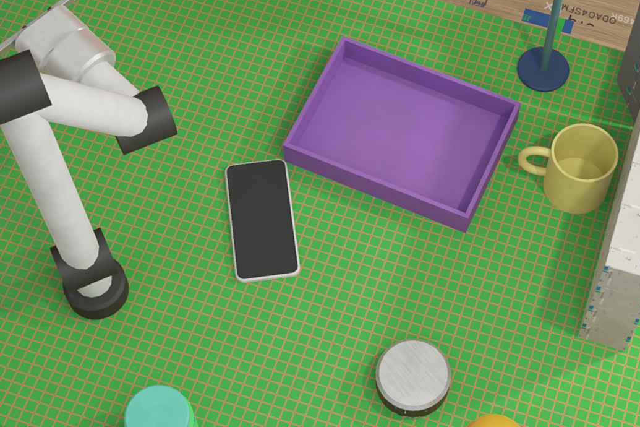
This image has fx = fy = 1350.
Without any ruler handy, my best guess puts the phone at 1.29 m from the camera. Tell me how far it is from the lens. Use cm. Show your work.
Actual span ≈ 7.6 cm
Opposite edges: (230, 224), (293, 216)
Span in the image = √((293 - 230)² + (224 - 216)²) = 64 px
Distance = focal length × actual span / span in the image = 1350 × 7.6 / 64 = 160.3 cm
